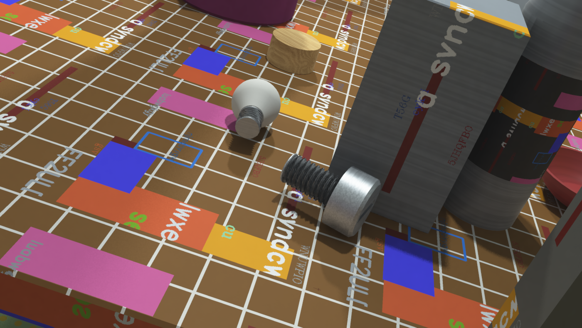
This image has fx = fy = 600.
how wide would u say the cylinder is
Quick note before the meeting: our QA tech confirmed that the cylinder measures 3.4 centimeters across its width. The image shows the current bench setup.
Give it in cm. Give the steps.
Physical size = 3.4 cm (from the question)
So the width is 3.4 cm.
